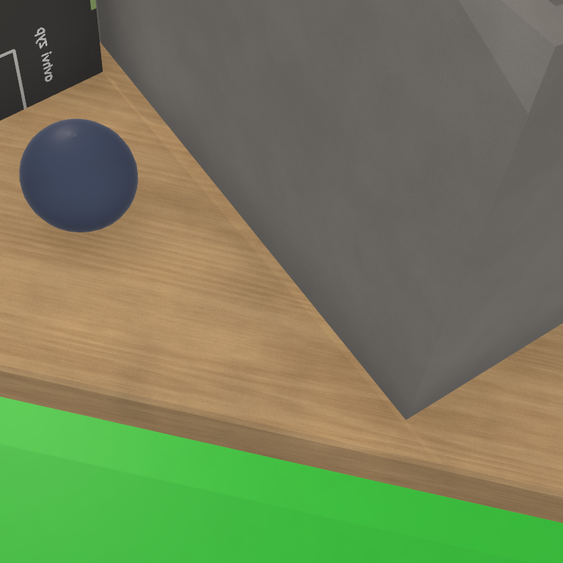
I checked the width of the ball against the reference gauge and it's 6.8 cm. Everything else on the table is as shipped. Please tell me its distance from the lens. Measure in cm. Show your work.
Physical size = 6.8 cm (your figure)
Edge pixels: (19, 175), (137, 175)
Apparent size = 137 - 19 = 118 px
Focal length ≈ 870 px
Depth = focal length × physical size / apparent size = 870 × 6.8 / 118 = 50.1 cm
